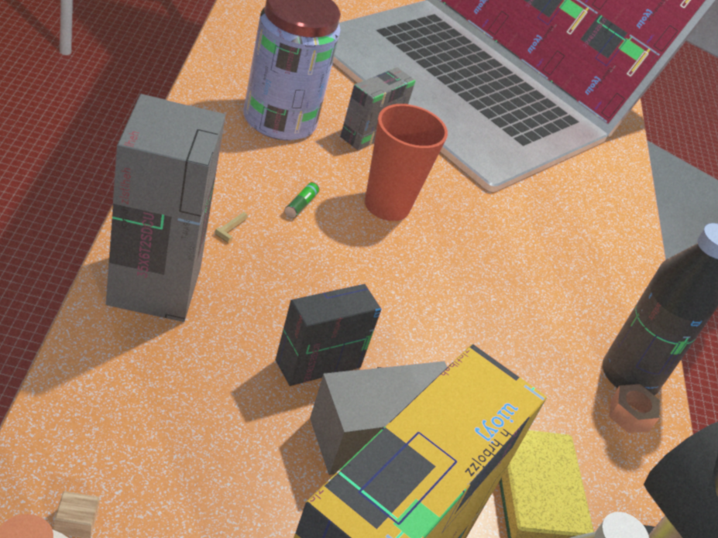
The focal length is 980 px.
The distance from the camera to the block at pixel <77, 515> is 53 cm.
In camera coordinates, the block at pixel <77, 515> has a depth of 53 cm.
